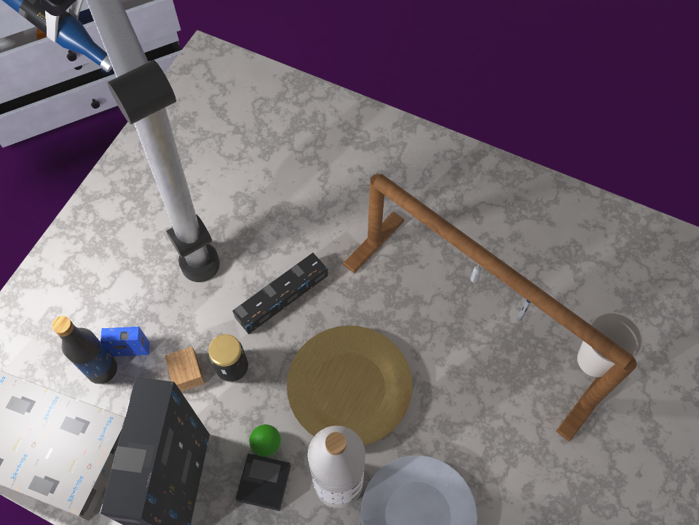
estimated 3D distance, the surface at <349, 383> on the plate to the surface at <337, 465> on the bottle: 13.3 in.
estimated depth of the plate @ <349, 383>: 57.5 in.
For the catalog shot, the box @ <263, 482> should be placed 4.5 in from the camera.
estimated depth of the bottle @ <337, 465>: 44.6 in.
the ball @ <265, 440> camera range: 53.6 in.
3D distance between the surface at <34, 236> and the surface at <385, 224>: 56.4 in.
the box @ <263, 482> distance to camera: 53.4 in.
